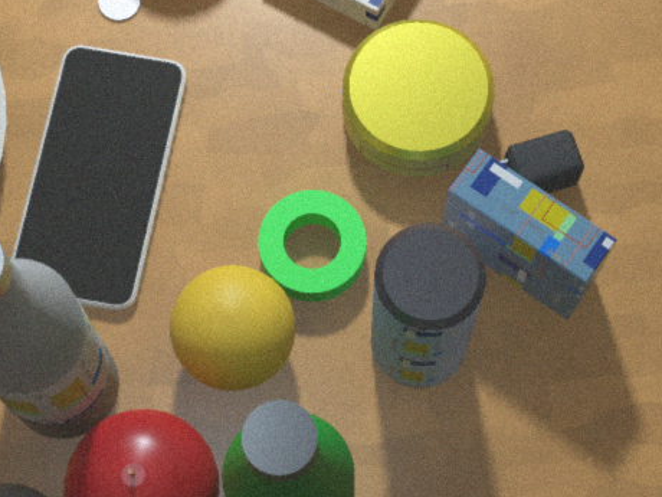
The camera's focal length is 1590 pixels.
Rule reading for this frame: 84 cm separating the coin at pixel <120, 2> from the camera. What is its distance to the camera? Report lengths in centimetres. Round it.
84 cm
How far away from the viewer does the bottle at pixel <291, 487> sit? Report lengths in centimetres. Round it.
59 cm
